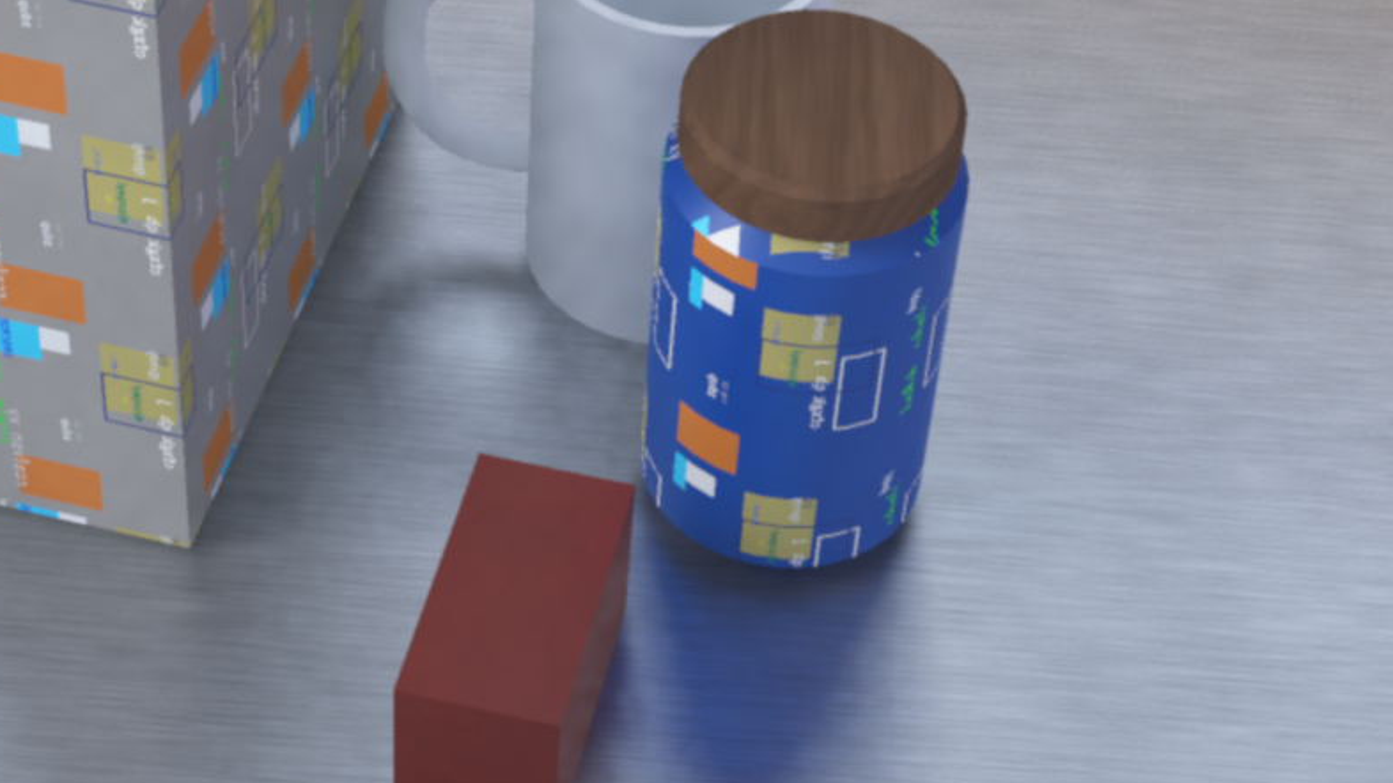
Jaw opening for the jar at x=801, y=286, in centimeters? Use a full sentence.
Width-wise, the jar at x=801, y=286 comes in at 6.2 cm.
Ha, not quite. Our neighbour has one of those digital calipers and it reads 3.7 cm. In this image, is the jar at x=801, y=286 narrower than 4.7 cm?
Yes.
